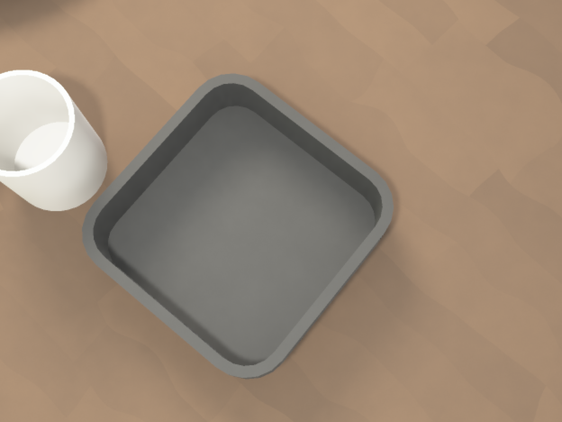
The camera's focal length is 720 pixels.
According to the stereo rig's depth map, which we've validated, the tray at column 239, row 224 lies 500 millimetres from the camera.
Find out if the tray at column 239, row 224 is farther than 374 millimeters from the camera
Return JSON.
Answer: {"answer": true}
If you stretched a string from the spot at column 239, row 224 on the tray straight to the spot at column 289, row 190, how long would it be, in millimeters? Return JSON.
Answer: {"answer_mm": 43}
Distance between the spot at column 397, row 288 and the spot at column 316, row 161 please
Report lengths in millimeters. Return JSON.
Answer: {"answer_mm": 104}
